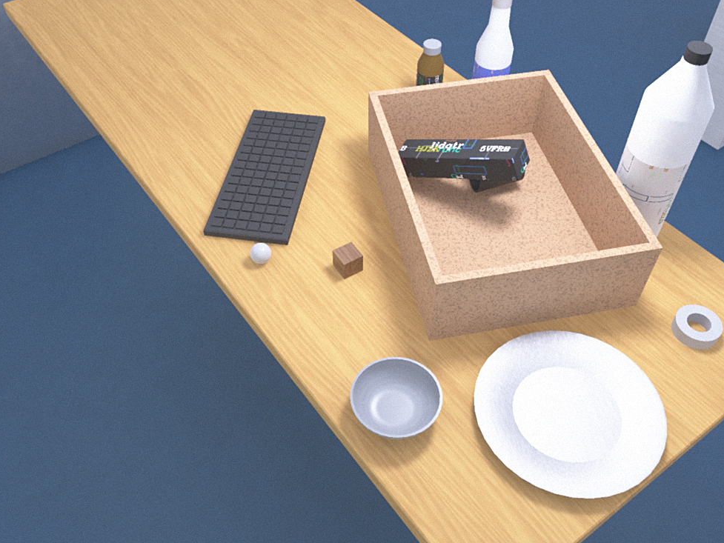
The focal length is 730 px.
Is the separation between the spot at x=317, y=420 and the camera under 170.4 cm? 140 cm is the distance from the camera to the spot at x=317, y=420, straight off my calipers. Yes.
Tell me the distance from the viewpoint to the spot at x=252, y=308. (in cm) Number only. 86.4
